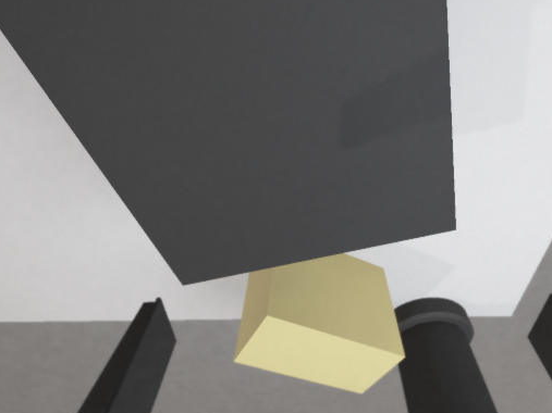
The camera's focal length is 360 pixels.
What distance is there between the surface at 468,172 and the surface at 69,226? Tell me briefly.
Just about 313 millimetres.
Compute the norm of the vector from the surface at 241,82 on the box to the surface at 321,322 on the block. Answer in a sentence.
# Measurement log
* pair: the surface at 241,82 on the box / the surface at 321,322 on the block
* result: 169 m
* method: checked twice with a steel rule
I think there's been a mix-up: it looks like 169 millimetres, not 169 m.
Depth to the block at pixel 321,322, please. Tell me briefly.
239 millimetres from the camera.
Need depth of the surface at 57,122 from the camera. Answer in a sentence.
I'd estimate 251 millimetres.
